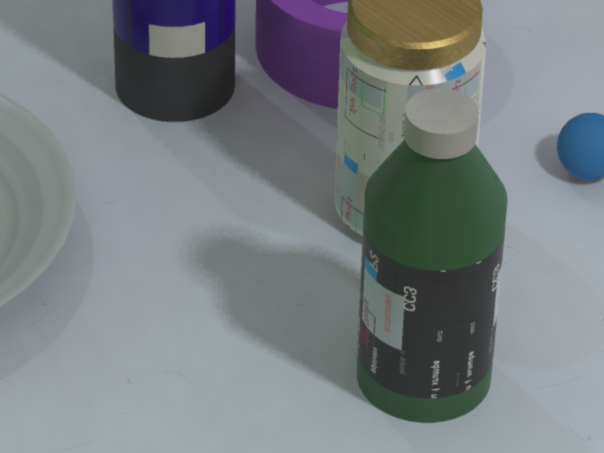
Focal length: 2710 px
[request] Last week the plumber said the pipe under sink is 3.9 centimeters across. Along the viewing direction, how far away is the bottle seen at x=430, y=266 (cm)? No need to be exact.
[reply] 112 centimeters.
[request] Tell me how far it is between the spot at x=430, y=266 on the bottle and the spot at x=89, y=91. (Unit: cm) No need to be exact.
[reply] 29 centimeters.
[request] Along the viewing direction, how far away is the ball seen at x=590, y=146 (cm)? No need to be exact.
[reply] 128 centimeters.
